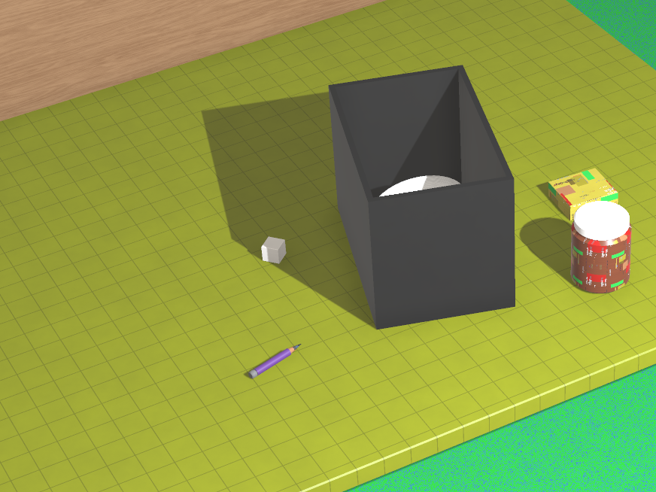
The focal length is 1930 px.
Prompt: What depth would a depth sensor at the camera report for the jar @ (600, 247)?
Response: approx. 2.68 m

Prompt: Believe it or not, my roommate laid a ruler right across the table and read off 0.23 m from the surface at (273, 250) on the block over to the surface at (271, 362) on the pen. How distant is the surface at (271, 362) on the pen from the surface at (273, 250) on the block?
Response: 0.23 m

